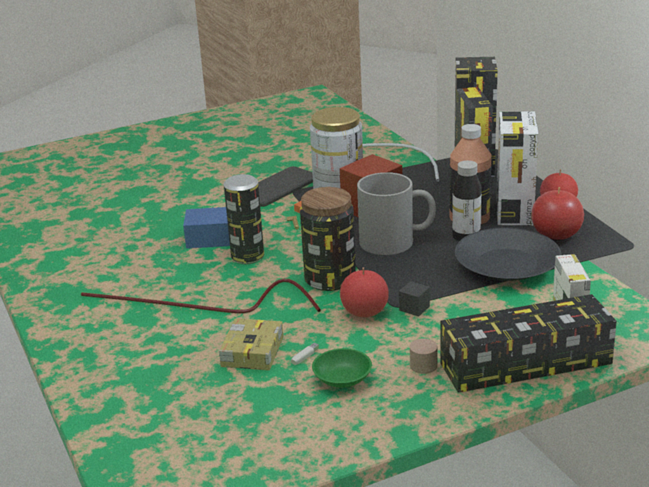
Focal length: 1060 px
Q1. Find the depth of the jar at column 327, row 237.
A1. 1.53m.

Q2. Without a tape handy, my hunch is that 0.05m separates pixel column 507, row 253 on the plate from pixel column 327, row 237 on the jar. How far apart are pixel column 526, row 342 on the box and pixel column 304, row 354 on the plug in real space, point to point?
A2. 0.29m.

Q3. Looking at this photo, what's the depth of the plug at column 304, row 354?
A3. 1.42m.

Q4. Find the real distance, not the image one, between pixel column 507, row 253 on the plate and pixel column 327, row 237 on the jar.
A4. 0.3m.

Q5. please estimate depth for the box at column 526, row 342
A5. 1.33m.

